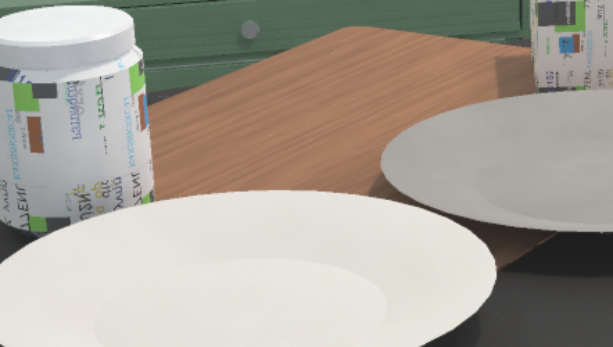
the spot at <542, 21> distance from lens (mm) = 1168
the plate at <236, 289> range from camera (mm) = 918
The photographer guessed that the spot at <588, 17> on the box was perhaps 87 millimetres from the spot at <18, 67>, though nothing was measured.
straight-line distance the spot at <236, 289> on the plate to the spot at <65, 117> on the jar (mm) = 136
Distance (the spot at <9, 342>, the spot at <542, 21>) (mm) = 461
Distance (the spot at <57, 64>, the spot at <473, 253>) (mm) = 233
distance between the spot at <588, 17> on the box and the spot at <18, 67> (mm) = 367
